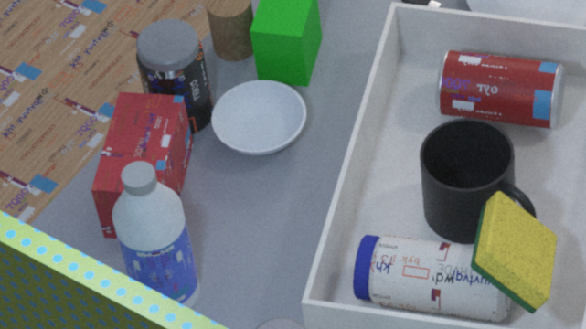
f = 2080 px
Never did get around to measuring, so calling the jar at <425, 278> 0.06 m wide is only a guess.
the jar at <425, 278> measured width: 0.07 m
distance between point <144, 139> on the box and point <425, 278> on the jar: 0.32 m
